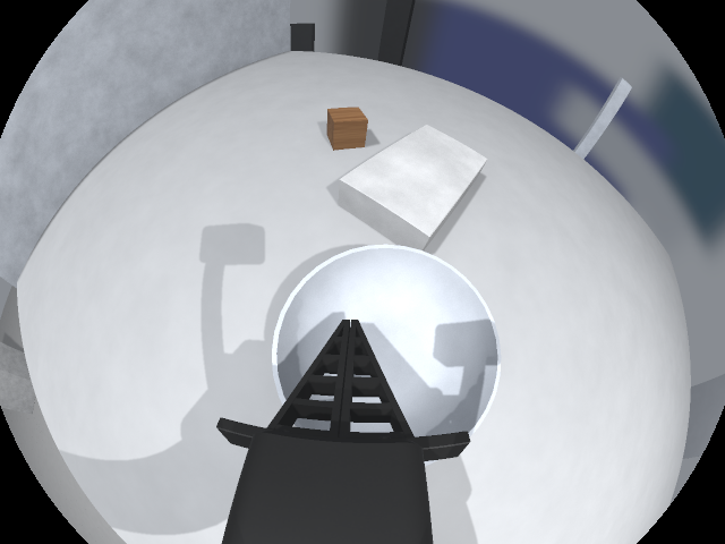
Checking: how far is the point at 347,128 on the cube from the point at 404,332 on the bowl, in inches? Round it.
about 9 in
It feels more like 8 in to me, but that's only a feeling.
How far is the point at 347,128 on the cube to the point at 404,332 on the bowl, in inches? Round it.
about 9 in
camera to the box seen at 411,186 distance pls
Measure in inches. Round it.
about 8 in
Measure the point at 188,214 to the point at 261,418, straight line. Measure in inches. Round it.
about 9 in
